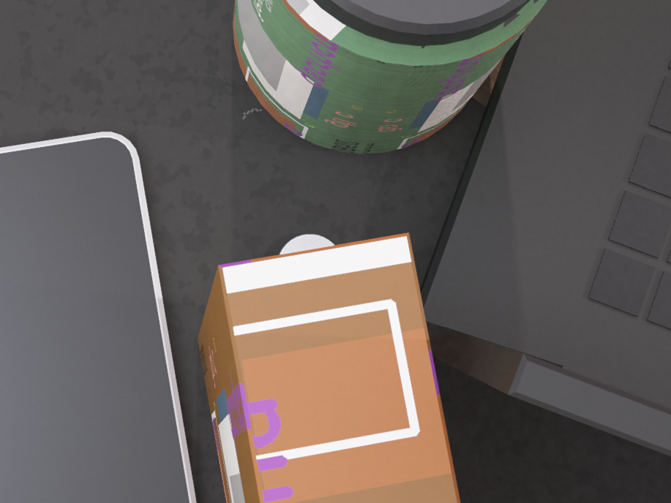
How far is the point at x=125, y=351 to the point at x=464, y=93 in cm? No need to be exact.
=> approximately 13 cm
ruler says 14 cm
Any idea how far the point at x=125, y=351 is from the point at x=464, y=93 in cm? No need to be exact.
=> 14 cm
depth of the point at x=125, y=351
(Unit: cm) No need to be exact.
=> approximately 60 cm
